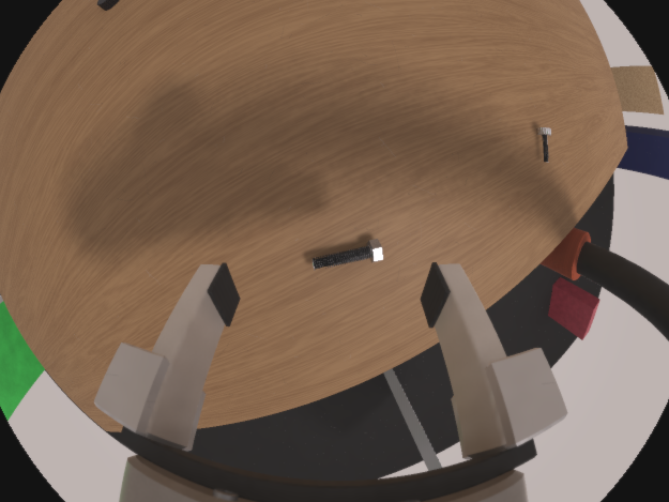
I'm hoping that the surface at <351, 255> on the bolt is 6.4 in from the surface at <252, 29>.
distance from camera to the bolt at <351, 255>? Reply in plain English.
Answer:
Approximately 6.4 in.
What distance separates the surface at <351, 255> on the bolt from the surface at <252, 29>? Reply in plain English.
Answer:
Around 7.6 in.
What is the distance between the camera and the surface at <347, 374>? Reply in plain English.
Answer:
Roughly 8.5 in from the viewpoint.
